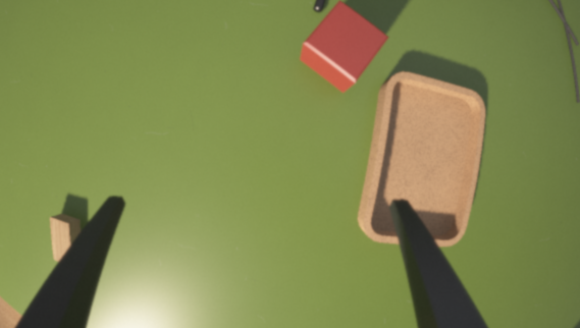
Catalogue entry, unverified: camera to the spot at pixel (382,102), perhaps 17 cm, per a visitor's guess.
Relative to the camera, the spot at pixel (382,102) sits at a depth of 20 cm.
